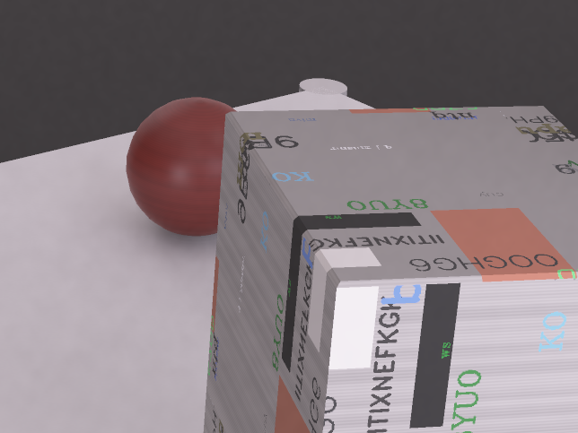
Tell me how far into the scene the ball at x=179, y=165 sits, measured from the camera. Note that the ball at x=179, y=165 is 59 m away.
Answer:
Roughly 58.6 centimetres. The 59 m figure must have the wrong number or unit.
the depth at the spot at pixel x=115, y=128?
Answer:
roughly 234.8 centimetres
